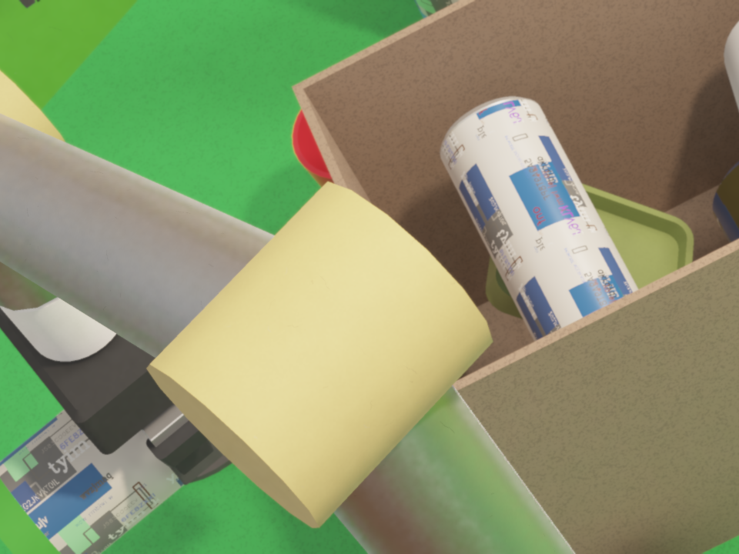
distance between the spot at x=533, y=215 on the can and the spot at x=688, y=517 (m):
0.174
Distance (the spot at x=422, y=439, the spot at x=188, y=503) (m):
0.697
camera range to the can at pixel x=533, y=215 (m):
1.065
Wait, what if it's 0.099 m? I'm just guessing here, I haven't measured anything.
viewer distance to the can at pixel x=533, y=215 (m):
1.065
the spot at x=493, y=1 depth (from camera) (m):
1.104
